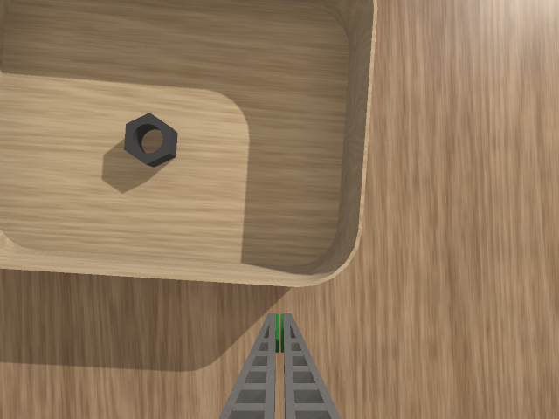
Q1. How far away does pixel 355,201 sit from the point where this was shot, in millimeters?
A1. 212 millimeters

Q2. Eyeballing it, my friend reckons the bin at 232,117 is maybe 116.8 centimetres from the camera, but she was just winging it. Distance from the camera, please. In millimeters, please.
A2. 256 millimeters

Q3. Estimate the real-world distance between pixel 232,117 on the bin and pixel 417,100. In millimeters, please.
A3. 146 millimeters

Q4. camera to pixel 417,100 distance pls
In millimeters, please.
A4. 264 millimeters

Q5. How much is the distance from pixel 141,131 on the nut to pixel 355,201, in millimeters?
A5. 162 millimeters

